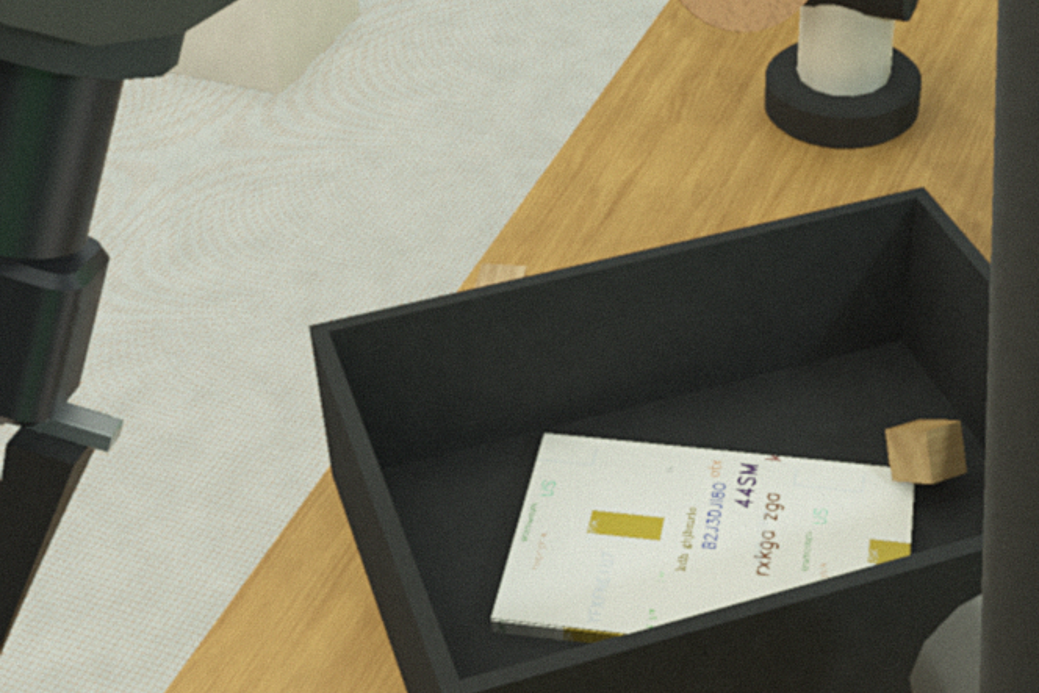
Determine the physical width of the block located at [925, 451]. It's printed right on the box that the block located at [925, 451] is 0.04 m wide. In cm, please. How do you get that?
Real size ≈ 4.0 cm (as stated)
There's nothing to calculate: the width is 4.0 cm.
